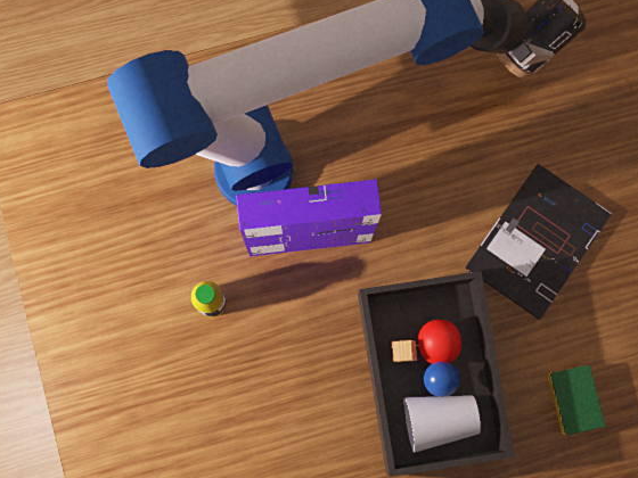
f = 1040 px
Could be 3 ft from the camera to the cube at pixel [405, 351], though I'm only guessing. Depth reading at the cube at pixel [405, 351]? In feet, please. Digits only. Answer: 5
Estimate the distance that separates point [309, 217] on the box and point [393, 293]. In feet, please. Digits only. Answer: 1
